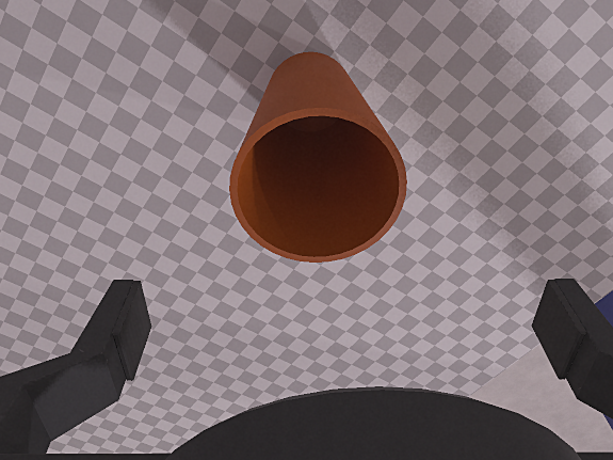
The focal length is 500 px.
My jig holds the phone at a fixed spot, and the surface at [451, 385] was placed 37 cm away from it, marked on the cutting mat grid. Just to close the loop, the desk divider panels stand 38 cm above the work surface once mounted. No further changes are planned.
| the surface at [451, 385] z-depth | 37 cm |
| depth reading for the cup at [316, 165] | 22.7 cm |
